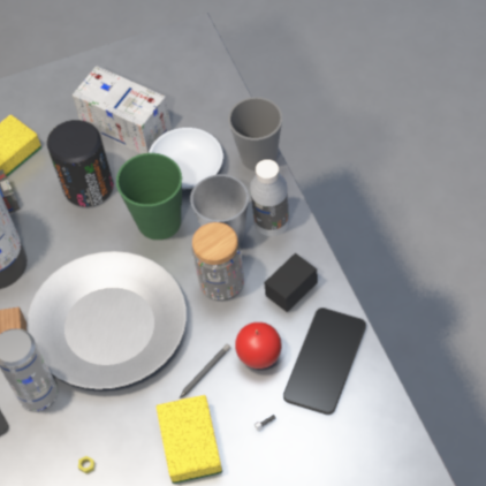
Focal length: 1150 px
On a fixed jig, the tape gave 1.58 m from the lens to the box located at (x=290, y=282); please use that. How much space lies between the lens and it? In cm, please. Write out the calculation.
Depth ≈ 158.0 cm (from the question)
So the depth is 158.0 cm.
